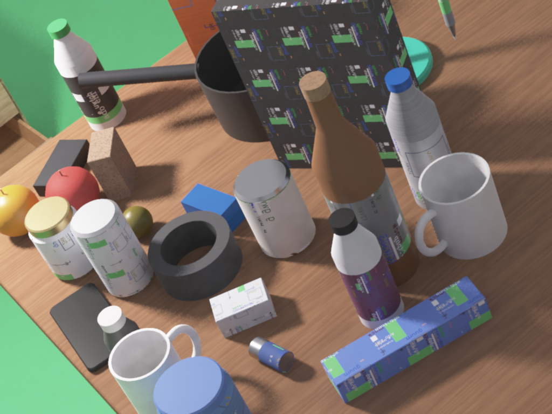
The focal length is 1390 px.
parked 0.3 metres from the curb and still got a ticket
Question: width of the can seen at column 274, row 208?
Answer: approx. 0.07 metres

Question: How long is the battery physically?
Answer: approx. 0.06 metres

